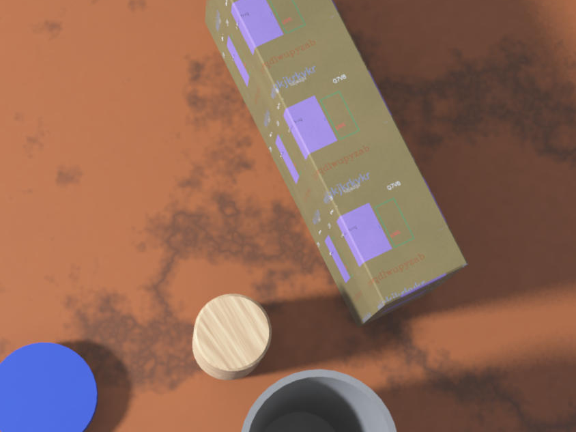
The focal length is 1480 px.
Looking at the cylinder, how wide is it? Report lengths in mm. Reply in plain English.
Approximately 34 millimeters.

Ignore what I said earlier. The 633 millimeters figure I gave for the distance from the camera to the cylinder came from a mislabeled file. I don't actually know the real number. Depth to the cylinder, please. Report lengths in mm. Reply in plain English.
Roughly 653 millimeters from the viewpoint.

